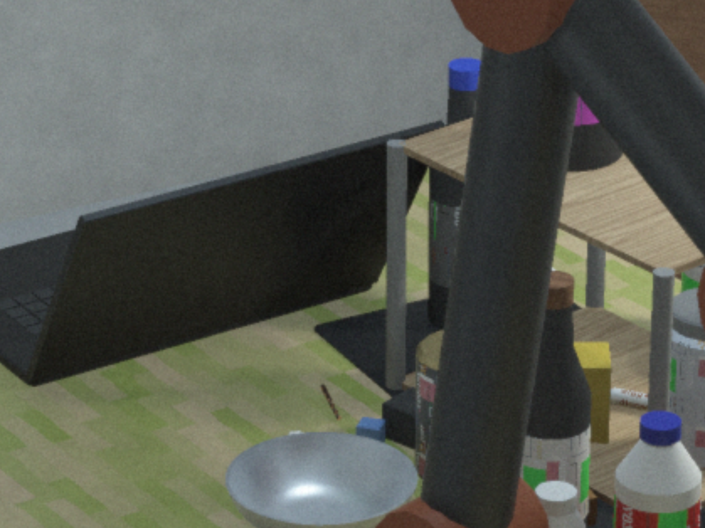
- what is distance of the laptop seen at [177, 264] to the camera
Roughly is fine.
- Approx. 10 feet.
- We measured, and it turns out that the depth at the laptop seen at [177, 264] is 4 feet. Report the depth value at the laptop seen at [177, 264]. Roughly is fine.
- 4 feet.
